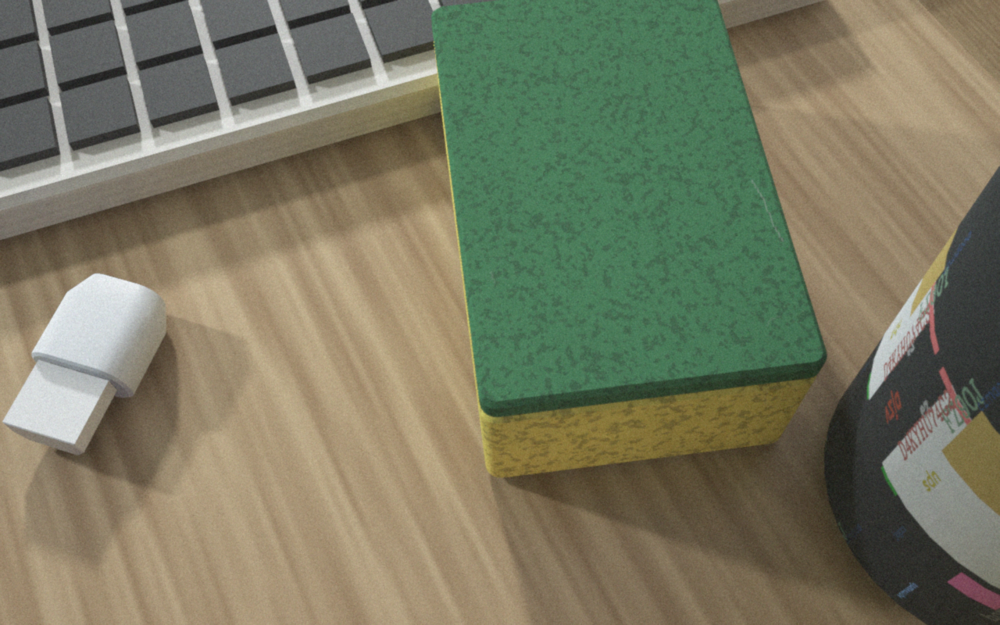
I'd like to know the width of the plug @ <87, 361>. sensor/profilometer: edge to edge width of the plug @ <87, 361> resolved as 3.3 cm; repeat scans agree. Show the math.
Physical size = 3.3 cm (as stated)
There's nothing to calculate: the width is 3.3 cm.
